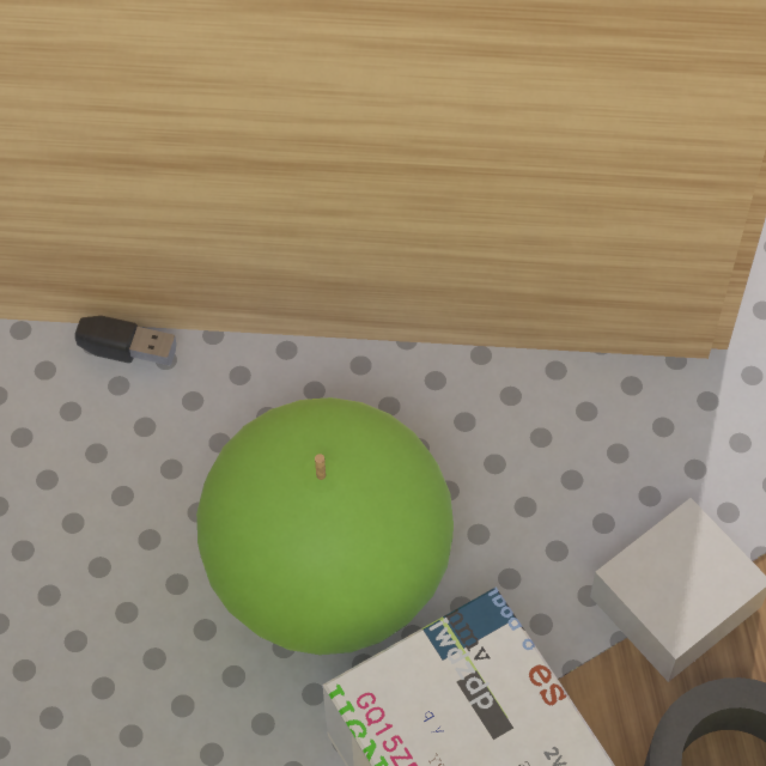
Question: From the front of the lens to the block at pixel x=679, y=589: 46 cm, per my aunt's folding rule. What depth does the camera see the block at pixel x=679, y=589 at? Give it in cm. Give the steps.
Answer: Depth ≈ 46.0 cm, as given
There's nothing to calculate: the depth is 46.0 cm.
